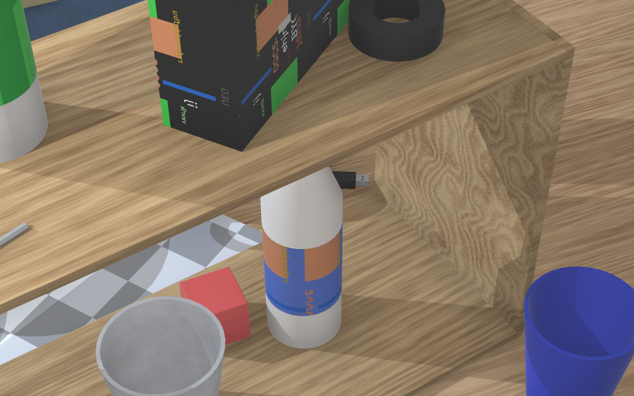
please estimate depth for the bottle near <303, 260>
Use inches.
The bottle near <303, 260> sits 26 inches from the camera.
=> 26 inches
